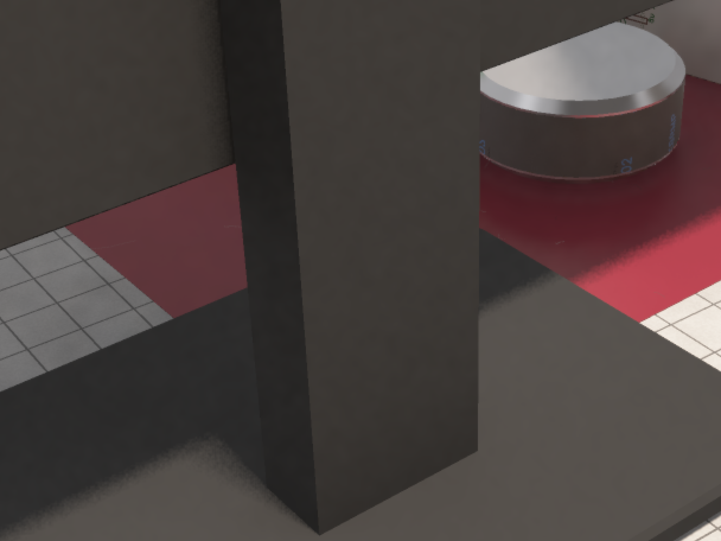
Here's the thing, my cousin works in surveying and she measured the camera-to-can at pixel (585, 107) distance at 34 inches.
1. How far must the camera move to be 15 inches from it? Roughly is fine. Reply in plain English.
Going by the figure you gave, it's 19 inches.
